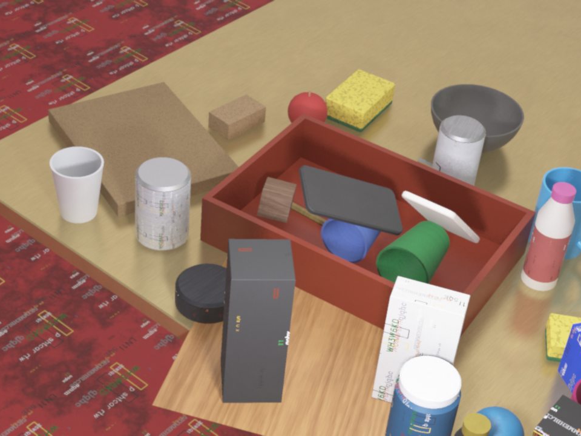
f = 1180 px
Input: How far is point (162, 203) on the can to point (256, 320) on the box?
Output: 0.3 m
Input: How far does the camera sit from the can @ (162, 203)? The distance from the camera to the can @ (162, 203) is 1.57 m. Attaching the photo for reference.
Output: 1.57 m
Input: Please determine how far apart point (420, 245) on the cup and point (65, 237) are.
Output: 0.49 m
